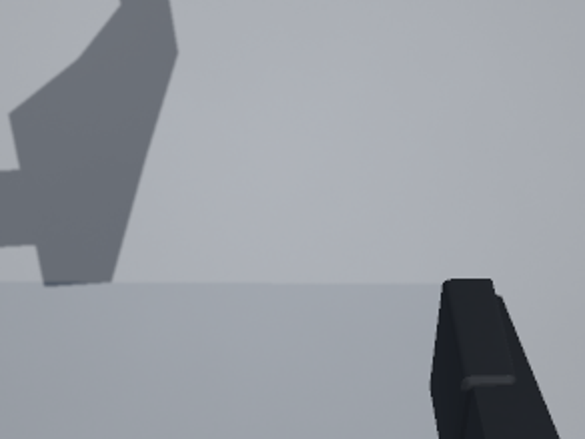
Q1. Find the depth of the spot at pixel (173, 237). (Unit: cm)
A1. 28.7 centimeters.

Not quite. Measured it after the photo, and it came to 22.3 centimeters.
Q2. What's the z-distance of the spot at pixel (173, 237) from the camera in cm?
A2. 22.3 centimeters.

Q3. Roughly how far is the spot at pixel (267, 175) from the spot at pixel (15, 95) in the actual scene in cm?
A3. 4.3 centimeters.

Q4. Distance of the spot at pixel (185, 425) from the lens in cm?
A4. 23 centimeters.

